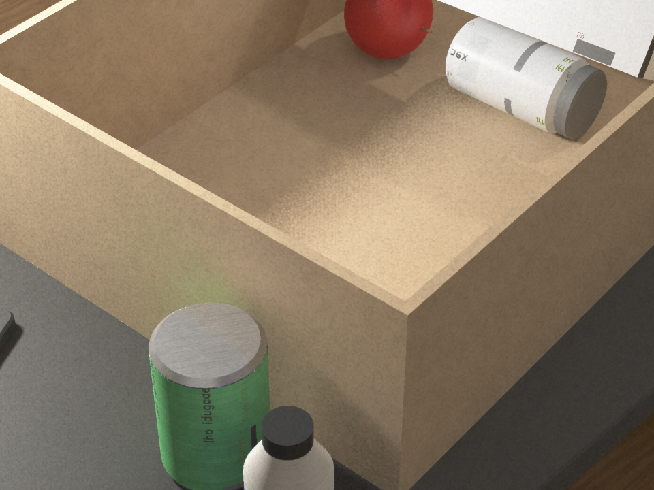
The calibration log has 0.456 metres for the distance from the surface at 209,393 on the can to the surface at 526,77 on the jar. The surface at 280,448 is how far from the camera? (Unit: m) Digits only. 0.834
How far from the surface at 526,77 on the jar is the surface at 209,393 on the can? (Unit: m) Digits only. 0.456
